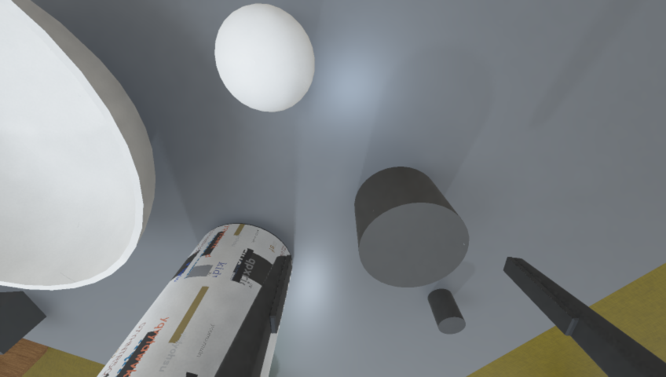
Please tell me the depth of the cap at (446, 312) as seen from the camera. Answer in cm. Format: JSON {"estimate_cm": 17.4}
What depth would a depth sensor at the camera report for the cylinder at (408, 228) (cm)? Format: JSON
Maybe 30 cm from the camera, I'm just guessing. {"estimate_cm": 11.6}
